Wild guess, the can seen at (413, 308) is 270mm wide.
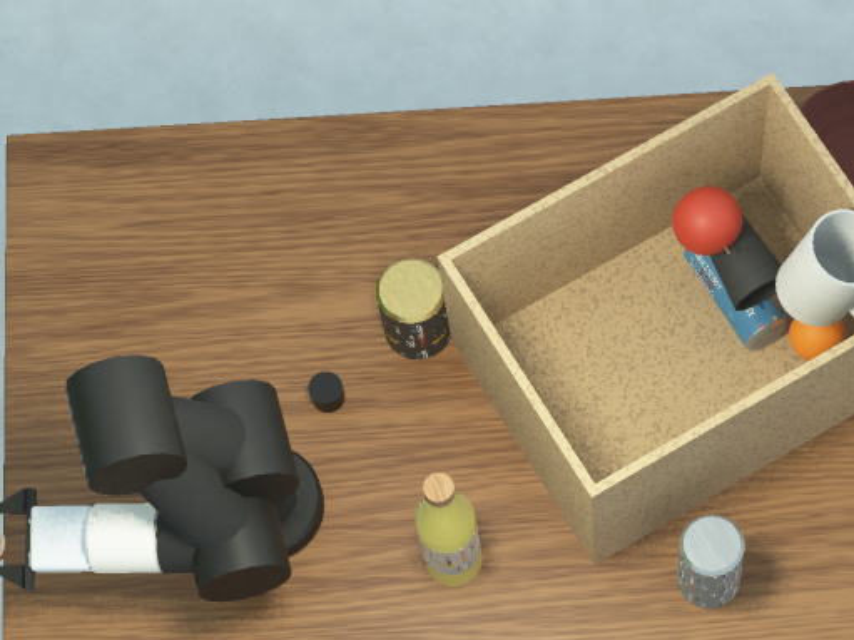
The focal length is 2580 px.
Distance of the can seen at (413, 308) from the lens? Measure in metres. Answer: The distance from the camera to the can seen at (413, 308) is 2.69 m.
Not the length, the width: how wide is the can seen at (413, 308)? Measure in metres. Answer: In reality, the can seen at (413, 308) is 0.07 m wide.
